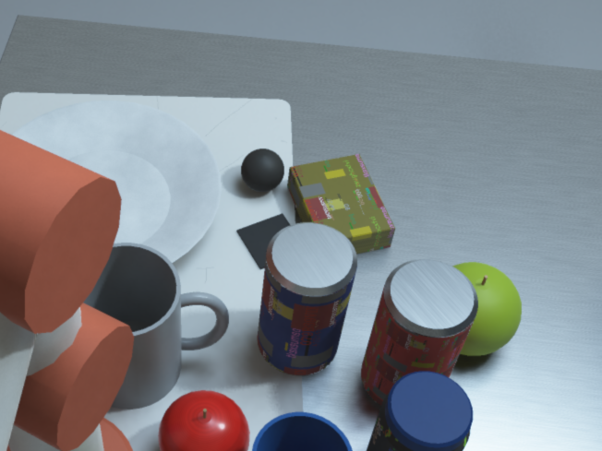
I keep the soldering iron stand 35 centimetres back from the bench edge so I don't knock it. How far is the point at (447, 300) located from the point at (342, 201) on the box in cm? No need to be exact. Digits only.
20
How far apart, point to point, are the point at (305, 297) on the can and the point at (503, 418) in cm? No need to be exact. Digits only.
20
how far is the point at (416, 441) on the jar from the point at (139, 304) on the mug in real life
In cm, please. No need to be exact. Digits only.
26
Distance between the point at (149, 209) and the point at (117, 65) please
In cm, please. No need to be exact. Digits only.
20
